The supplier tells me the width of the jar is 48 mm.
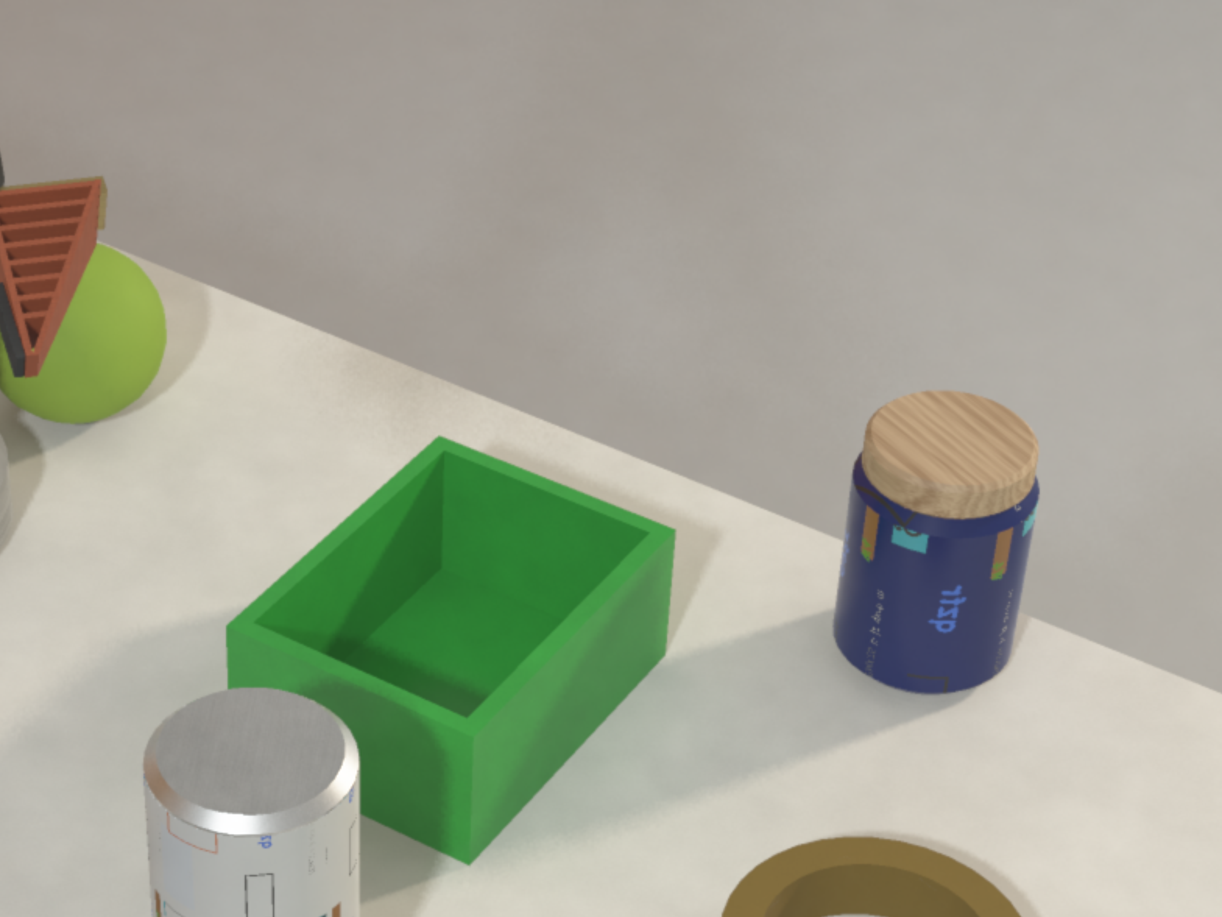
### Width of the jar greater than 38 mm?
Yes.

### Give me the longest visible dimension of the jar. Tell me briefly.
It's 81 mm long.

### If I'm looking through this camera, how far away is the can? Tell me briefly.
Depth: 658 mm.

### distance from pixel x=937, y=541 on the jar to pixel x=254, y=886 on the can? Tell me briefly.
223 mm

